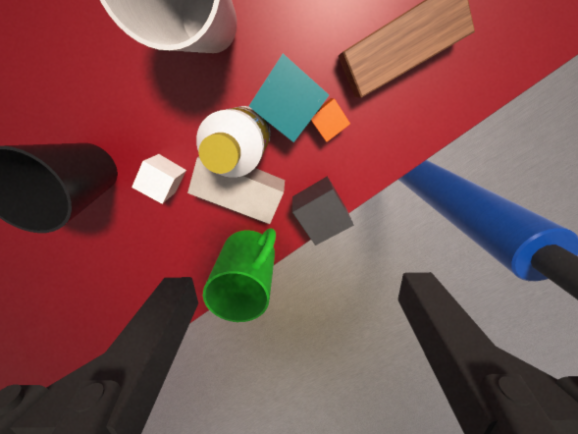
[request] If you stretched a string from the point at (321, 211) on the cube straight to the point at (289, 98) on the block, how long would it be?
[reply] about 12.4 cm
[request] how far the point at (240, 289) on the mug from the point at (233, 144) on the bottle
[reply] about 23.2 cm
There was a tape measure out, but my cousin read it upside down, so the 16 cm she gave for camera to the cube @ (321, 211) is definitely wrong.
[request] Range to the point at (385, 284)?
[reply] about 159.7 cm
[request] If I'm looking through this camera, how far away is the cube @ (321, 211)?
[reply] about 29.6 cm
